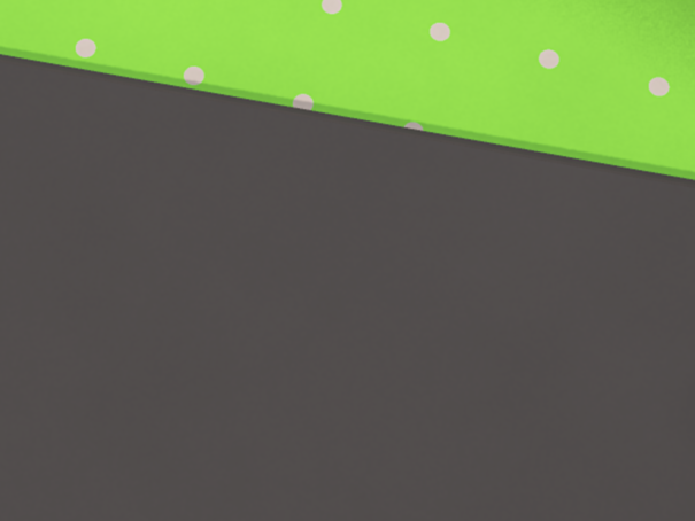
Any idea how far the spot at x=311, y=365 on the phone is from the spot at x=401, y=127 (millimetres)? 38 mm
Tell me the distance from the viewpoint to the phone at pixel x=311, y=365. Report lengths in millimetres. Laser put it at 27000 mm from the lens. About 251 mm, going by the photo. Is 27000 mm a typo?
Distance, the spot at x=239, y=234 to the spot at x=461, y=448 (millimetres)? 42 mm
